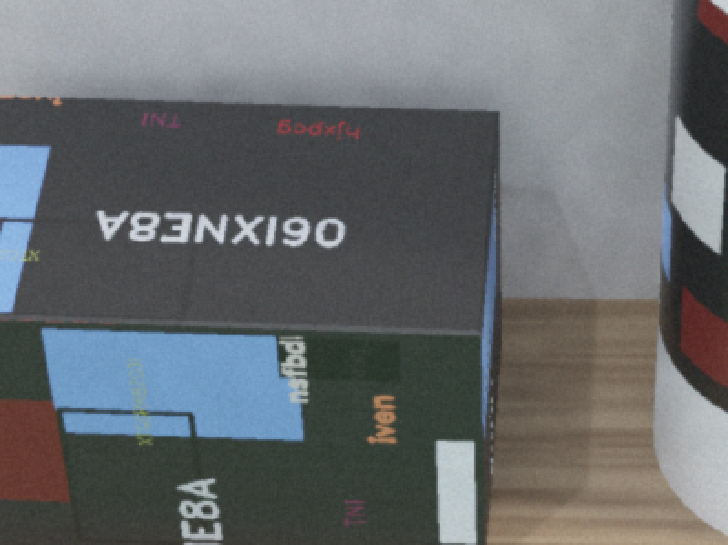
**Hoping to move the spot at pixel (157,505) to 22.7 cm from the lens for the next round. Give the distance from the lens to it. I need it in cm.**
67

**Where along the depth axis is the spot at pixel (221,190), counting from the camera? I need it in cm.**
65.7

